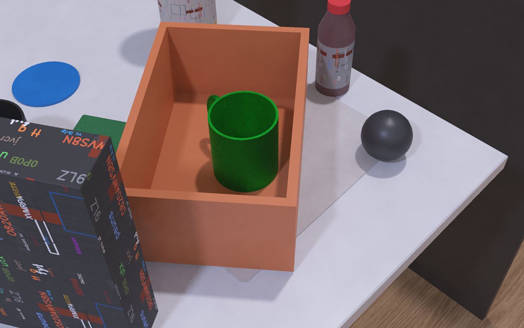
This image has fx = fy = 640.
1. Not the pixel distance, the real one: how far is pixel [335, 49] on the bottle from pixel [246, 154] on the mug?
8.5 inches
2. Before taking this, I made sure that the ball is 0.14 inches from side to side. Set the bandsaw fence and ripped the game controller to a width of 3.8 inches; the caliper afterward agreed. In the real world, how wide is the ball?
About 2.6 inches, going by the photo. Is 0.14 inches a typo?
